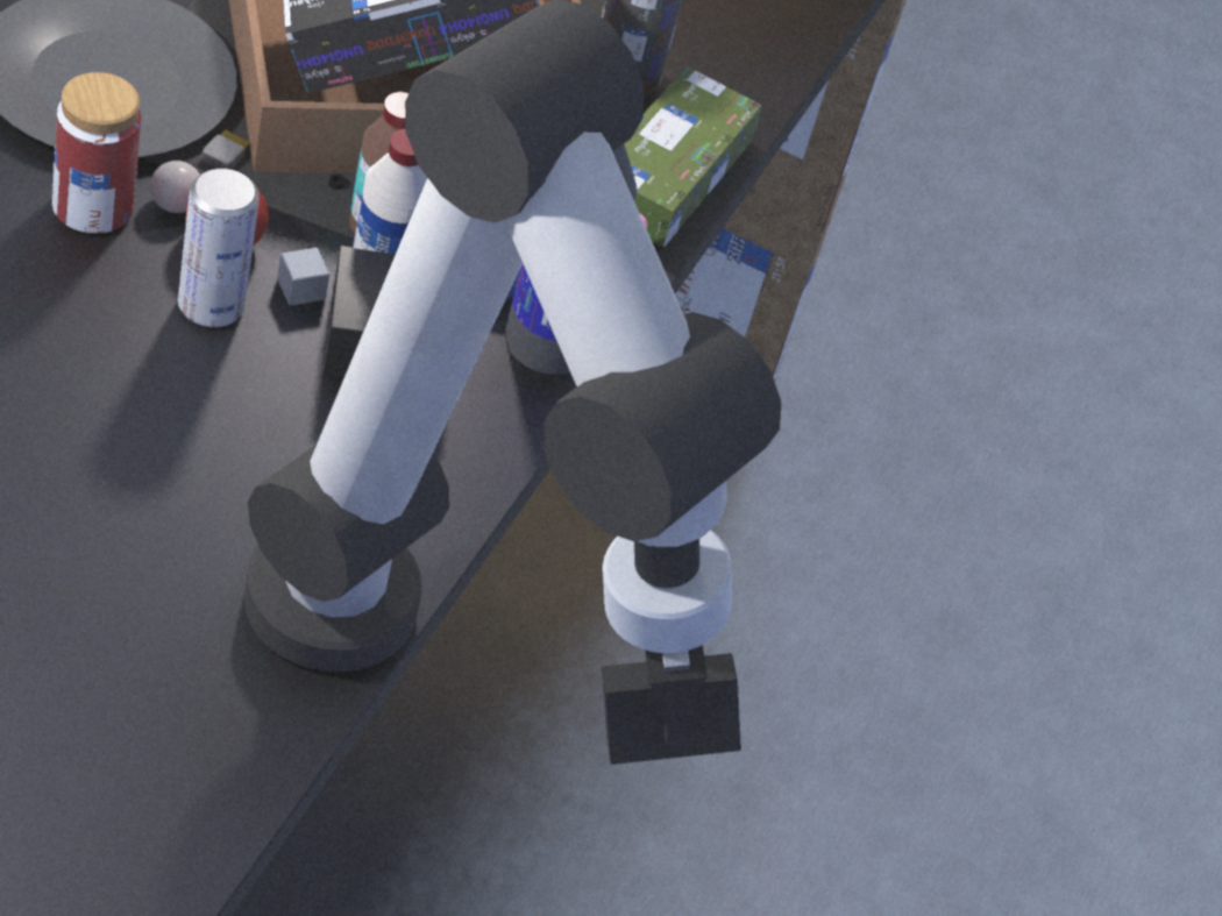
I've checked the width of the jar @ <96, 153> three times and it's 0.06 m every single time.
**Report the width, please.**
0.06 m, going by the figure you gave.

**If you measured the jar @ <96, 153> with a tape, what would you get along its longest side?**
It's 0.13 m long.

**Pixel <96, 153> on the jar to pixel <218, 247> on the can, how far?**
It comes to 0.13 m.

